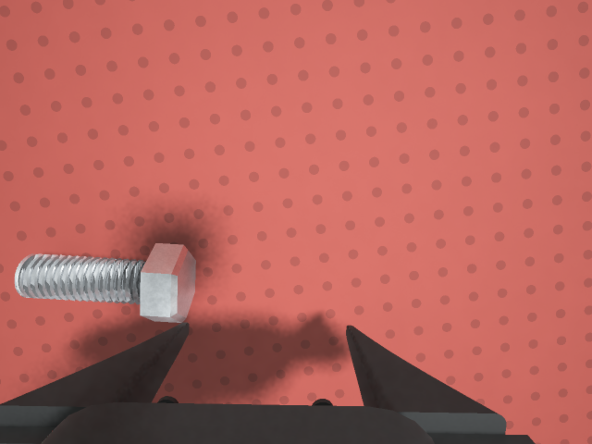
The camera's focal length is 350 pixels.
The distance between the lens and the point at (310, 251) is 17.3cm.
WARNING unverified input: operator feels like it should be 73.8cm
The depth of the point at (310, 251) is 17.3cm.
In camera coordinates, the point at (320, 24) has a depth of 16cm.
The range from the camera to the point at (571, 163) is 16.9cm.
